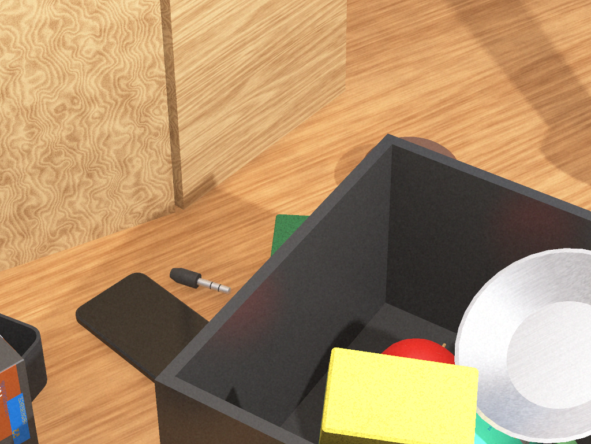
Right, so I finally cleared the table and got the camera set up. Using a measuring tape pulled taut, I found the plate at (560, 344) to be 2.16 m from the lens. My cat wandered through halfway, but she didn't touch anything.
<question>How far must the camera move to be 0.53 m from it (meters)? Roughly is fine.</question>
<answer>1.63 m.</answer>
